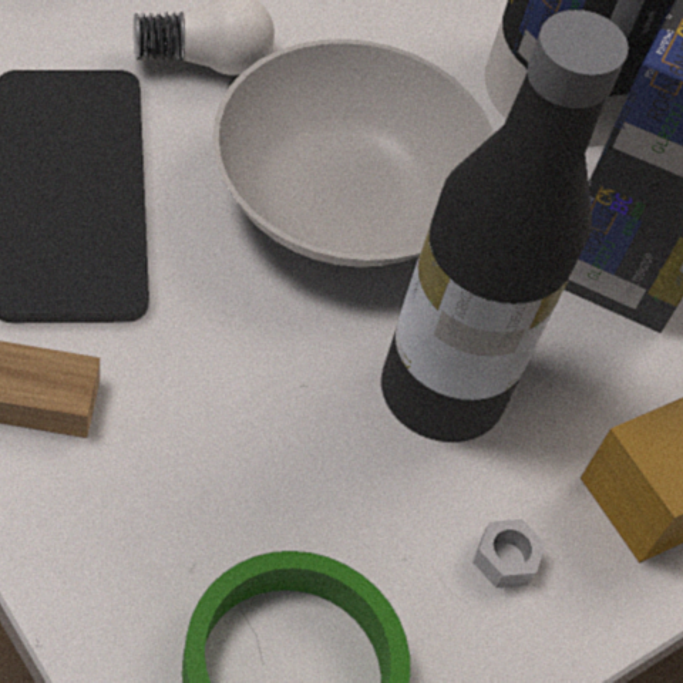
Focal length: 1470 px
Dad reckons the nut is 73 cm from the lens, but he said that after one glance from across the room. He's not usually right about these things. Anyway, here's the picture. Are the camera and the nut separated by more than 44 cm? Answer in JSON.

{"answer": true}

